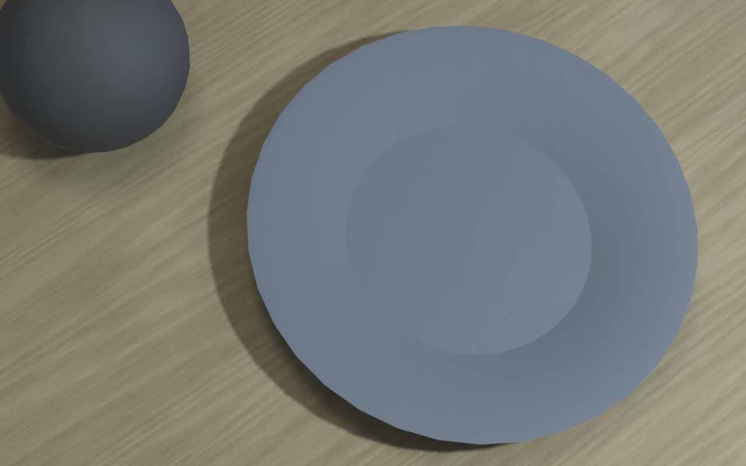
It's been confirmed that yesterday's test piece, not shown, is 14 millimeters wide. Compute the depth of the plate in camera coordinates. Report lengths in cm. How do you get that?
Real size ≈ 15.7 cm
Opposite edges: (253, 172), (691, 297)
Size in the image = √((691 − 253)² + (297 − 172)²) = 455 px
Focal length ≈ 1300 px
Depth = focal length × real size / size in the image = 1300 × 15.7 / 455 = 44.9 cm
